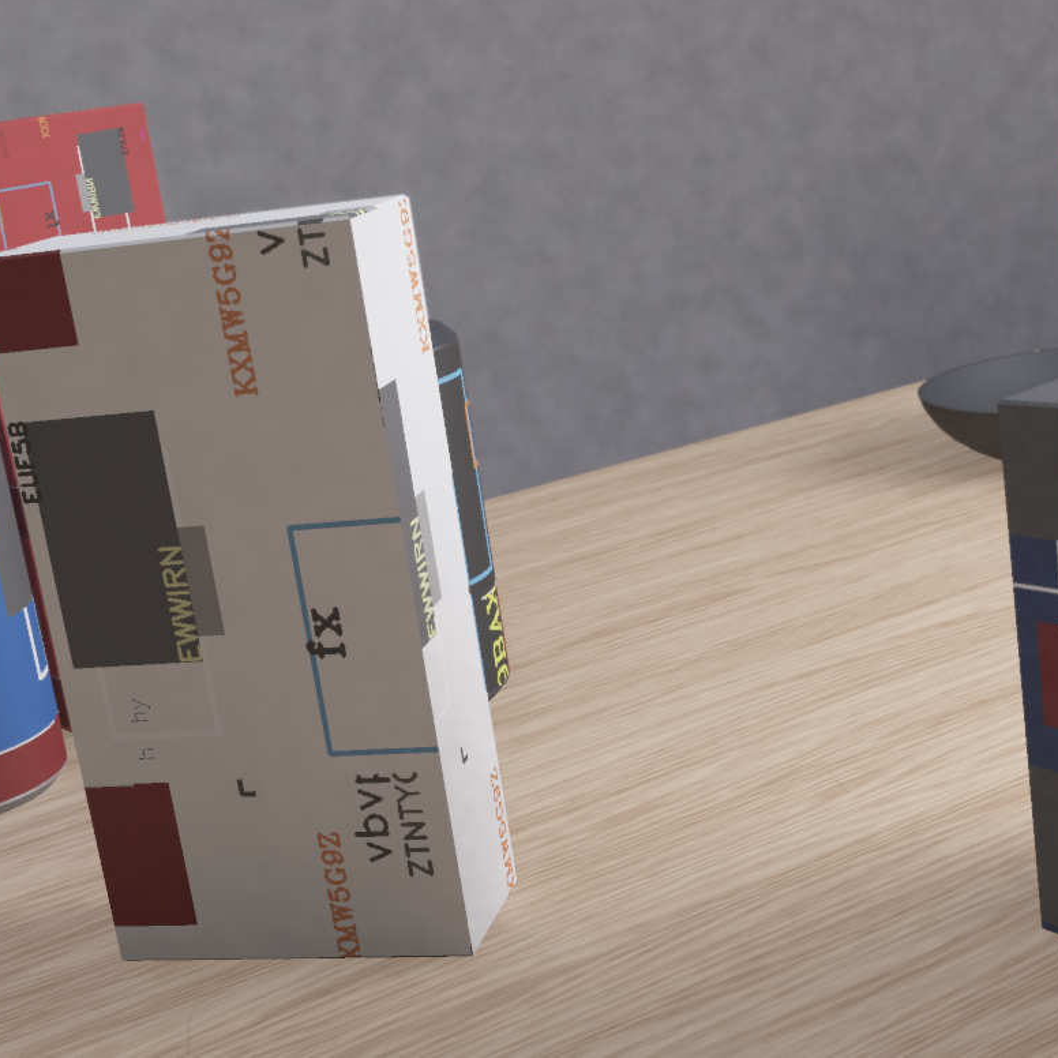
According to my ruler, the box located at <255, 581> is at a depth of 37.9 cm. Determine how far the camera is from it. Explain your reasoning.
Depth ≈ 37.9 cm (your figure)
No estimate is needed, so the answer is 37.9 cm.
